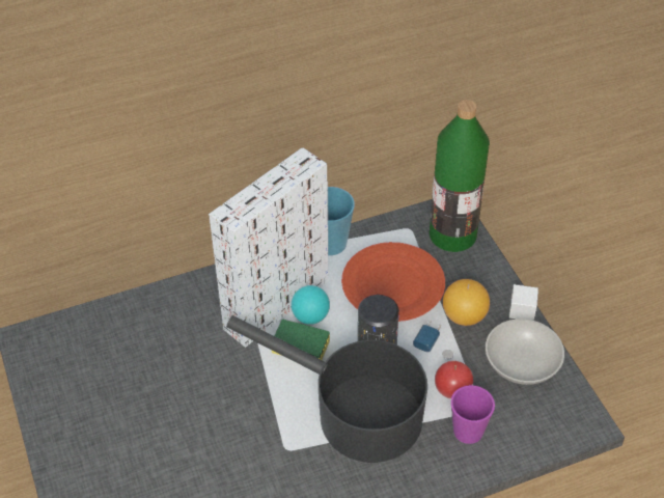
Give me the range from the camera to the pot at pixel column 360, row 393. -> About 1.86 metres
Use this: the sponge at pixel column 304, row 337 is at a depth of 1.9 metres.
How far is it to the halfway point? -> 0.95 metres
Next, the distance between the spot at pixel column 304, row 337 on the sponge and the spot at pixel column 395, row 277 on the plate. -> About 0.22 metres
